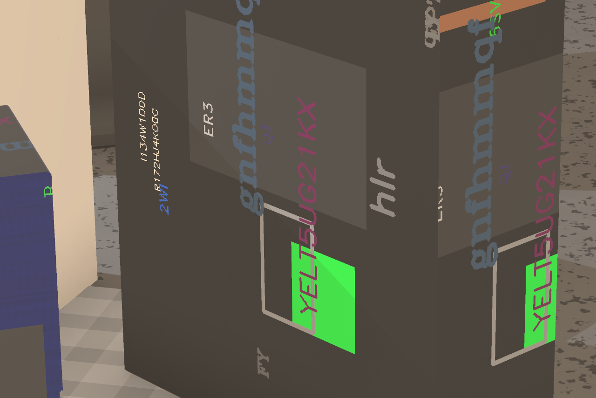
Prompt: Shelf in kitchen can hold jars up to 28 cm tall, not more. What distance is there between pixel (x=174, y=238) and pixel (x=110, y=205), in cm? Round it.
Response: 22 cm

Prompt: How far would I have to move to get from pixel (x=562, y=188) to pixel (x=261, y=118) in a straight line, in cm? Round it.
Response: 33 cm

